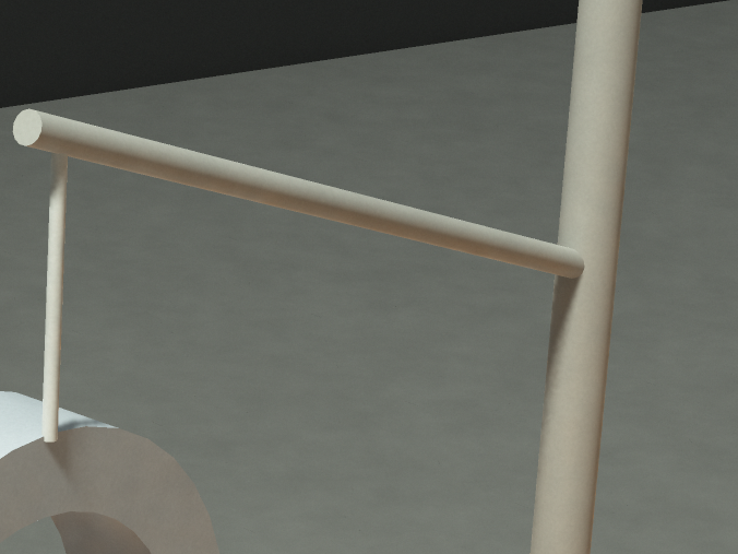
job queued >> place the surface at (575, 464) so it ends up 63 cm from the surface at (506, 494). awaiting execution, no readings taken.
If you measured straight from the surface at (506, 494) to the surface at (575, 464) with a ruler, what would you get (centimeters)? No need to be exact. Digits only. 233
